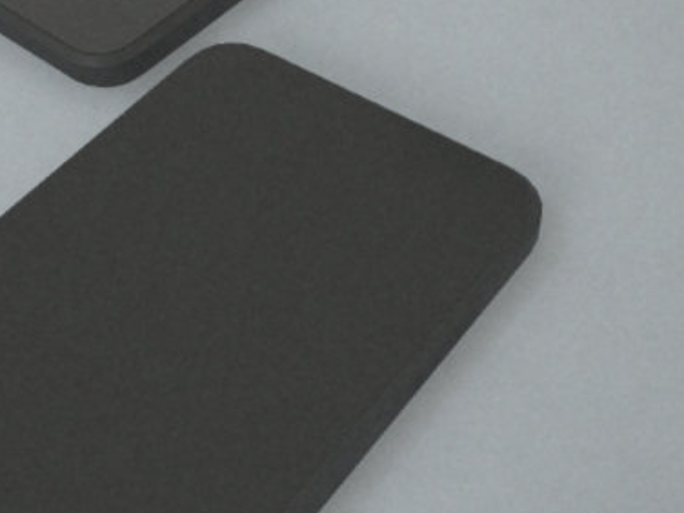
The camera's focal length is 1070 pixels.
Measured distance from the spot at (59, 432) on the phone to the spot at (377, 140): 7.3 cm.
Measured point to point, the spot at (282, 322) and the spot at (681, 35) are 10.4 cm apart.
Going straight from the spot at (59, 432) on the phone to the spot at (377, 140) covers 7.3 cm.
